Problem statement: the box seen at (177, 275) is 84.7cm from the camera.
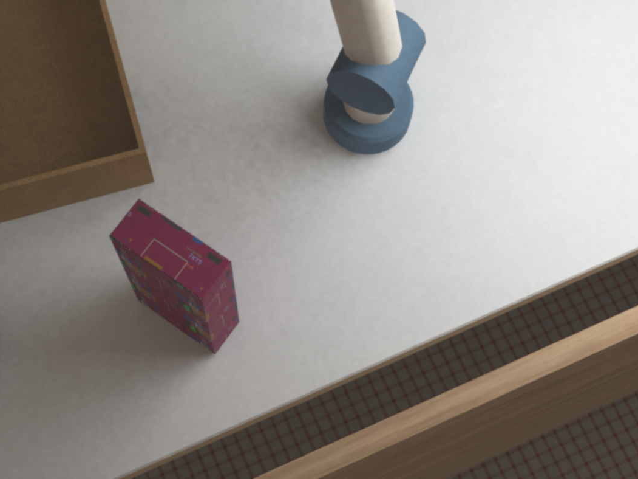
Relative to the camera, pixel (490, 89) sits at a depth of 112.2cm.
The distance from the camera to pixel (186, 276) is 84.7cm.
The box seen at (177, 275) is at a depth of 84.7cm.
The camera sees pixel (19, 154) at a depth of 107.7cm.
